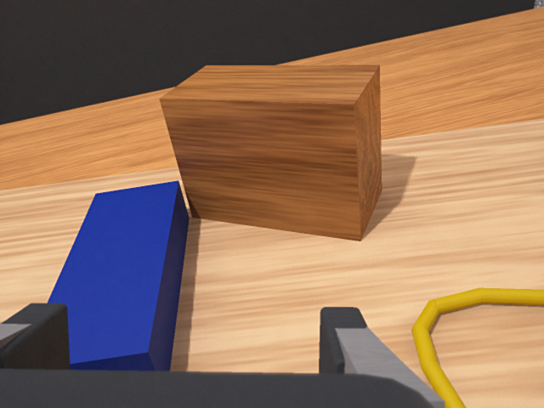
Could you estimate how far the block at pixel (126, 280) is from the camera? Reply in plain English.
Somewhere near 19.3 centimetres.
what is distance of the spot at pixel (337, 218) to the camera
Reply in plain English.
Somewhere near 22.8 centimetres.
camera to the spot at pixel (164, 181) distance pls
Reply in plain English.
Its depth is about 30.6 centimetres.
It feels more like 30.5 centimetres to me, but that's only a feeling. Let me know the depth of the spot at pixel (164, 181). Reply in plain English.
Close to 30.6 centimetres.
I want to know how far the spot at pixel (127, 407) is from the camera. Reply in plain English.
It's roughly 4.9 centimetres from the lens.
